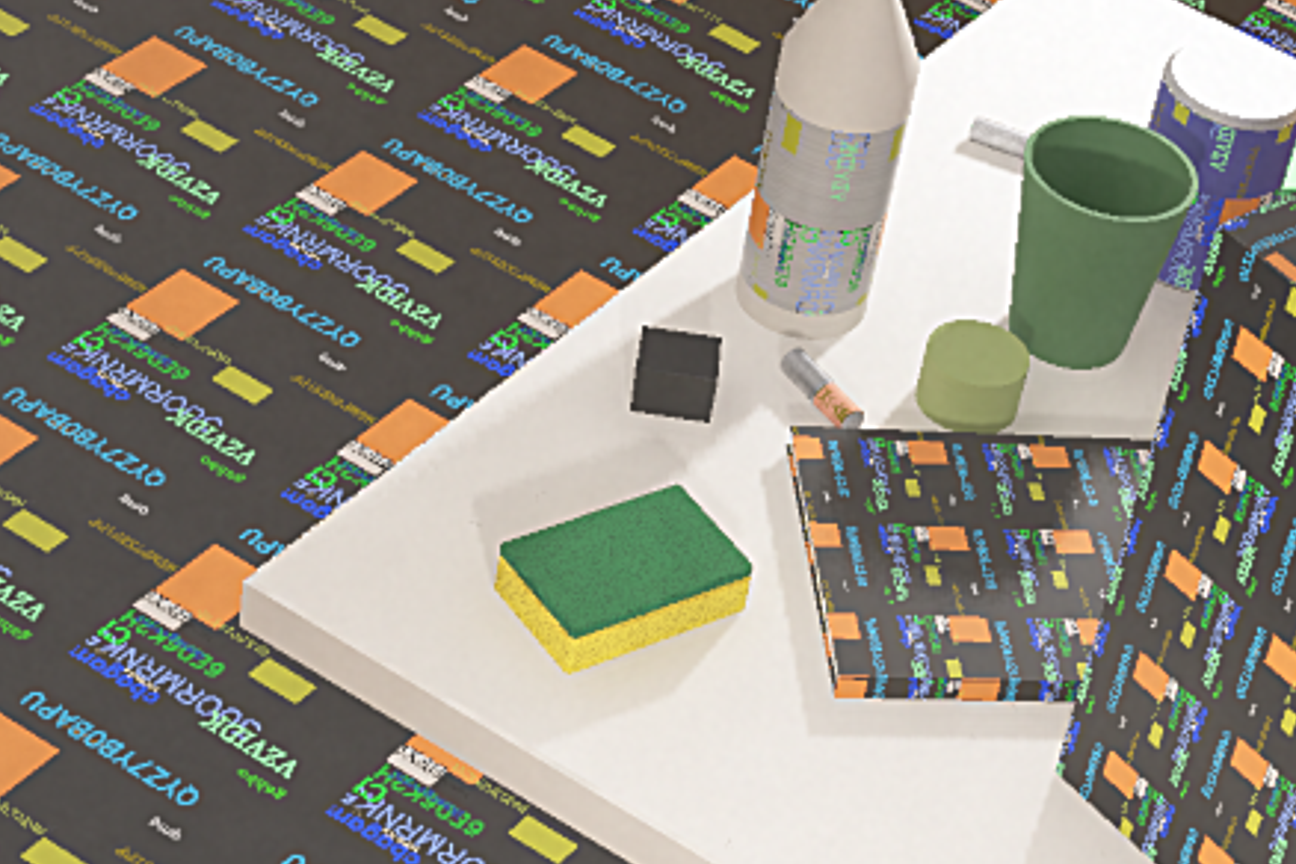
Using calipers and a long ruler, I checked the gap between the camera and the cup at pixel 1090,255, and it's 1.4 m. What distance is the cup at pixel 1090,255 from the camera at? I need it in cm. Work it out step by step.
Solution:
Distance from the camera = 140.0 cm, as given
Answer: 140.0 cm
